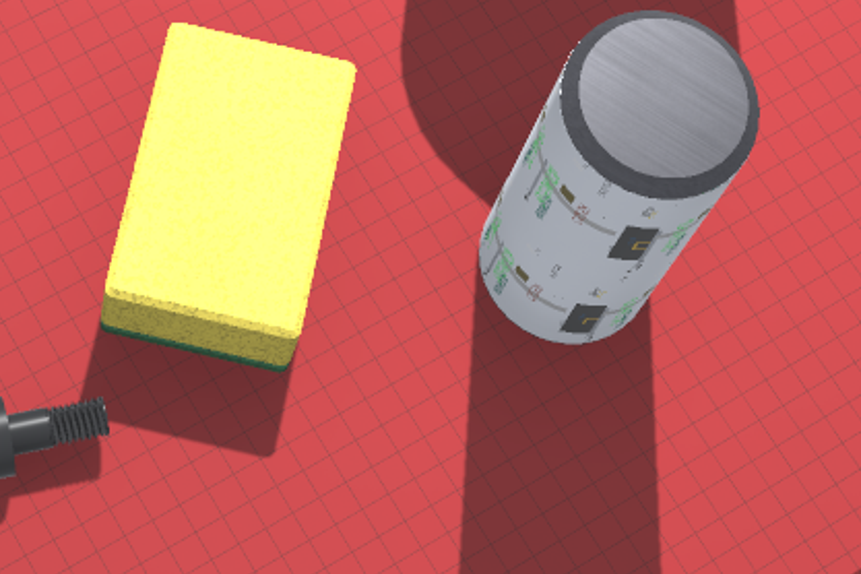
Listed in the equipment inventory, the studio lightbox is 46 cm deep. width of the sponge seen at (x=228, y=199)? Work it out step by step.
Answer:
Distance ≈ 79.3 cm
Edges: (133, 175), (322, 219)
Apparent size = √((322 - 133)² + (219 - 175)²) = 194 px
Focal length ≈ 2740 px
Actual size = distance × apparent size / focal length = 79.3 × 194 / 2740 = 5.6 cm
